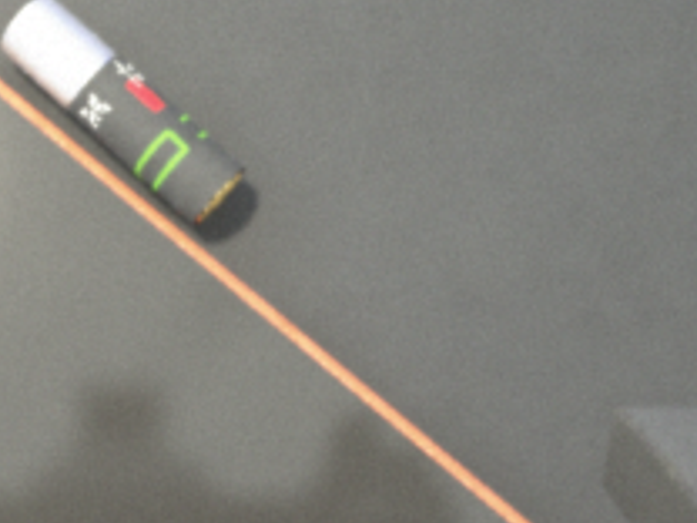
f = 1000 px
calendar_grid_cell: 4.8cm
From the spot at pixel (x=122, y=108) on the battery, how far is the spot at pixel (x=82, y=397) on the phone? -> 5.2cm
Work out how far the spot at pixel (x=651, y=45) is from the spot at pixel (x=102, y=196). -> 11.5cm
